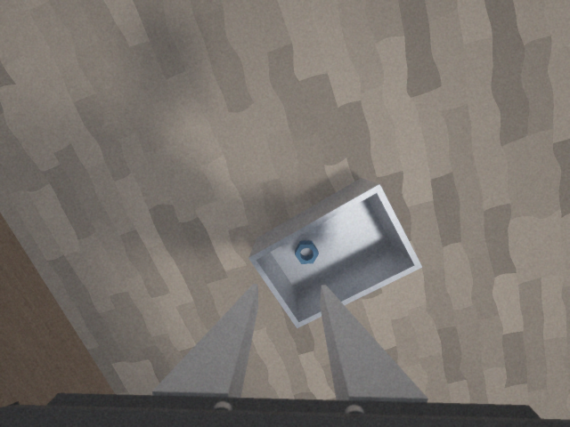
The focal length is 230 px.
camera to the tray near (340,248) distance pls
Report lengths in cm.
18.6

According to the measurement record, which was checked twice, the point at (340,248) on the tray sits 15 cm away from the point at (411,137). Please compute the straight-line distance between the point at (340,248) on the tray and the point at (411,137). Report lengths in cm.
15

